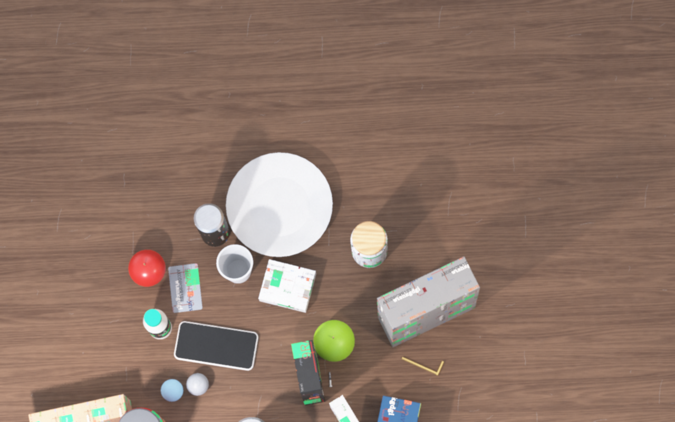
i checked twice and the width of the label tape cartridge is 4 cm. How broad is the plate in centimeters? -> about 19 cm
